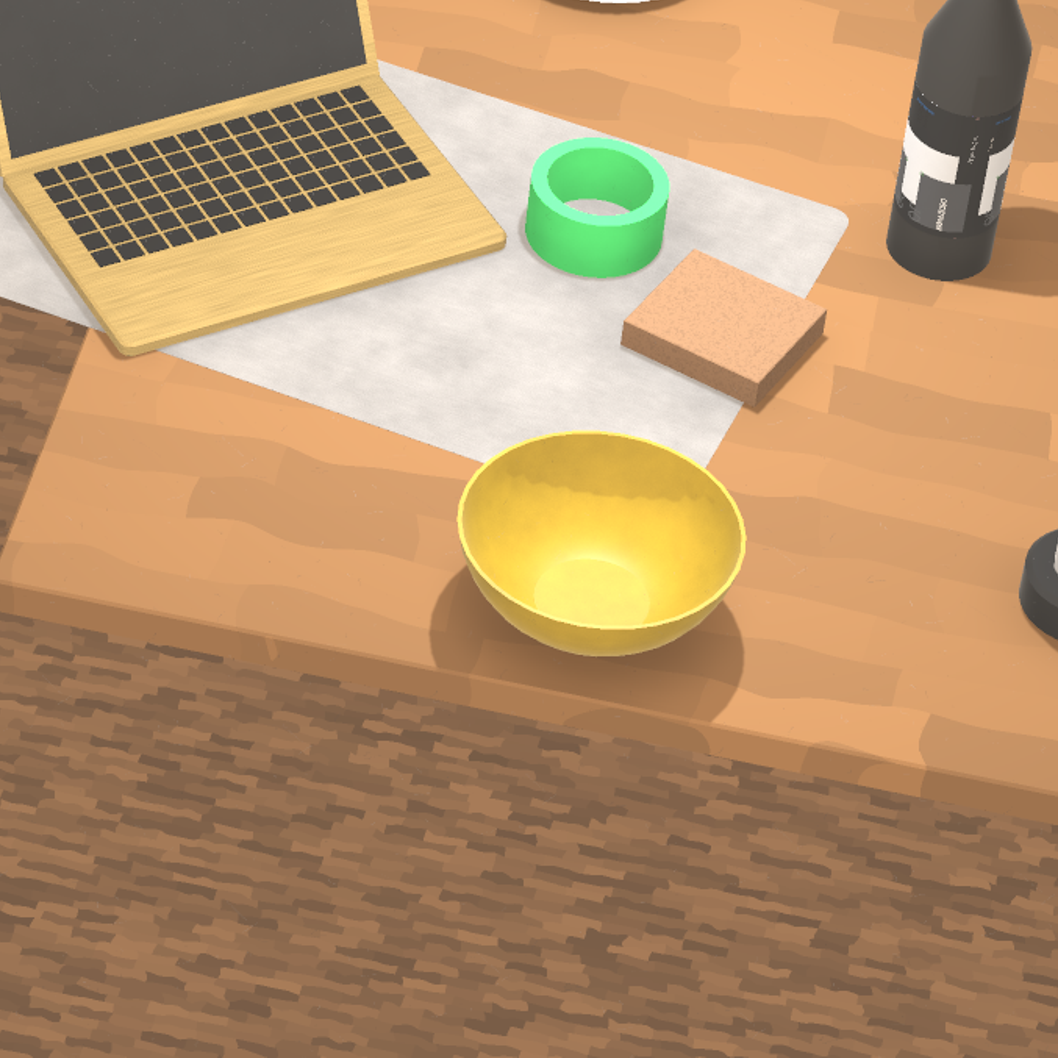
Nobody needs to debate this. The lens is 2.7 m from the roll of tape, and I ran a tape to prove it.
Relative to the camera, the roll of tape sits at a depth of 2.7 m.
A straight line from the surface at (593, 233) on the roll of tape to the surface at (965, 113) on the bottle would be 0.2 m long.
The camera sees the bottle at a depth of 2.7 m.
